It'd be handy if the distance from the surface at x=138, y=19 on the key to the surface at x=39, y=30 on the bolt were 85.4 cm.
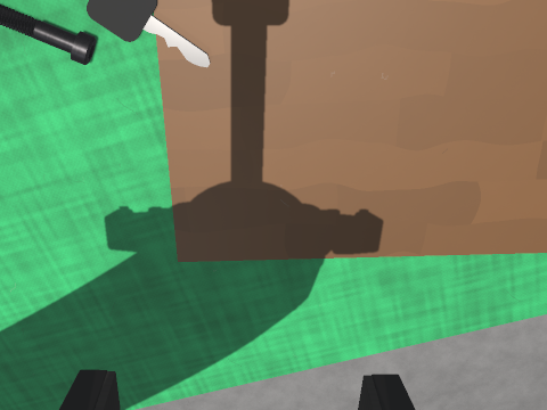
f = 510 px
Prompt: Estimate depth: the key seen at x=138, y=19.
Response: About 20.7 cm

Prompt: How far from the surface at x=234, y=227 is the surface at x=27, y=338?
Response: About 14 cm

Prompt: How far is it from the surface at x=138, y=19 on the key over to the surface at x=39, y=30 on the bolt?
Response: About 3.9 cm

